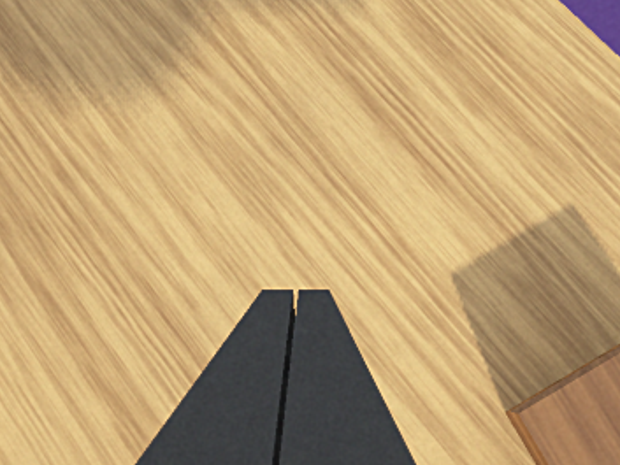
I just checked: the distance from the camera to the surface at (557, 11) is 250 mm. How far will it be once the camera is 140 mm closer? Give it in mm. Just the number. 110
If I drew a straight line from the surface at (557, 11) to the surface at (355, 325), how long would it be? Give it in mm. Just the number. 115
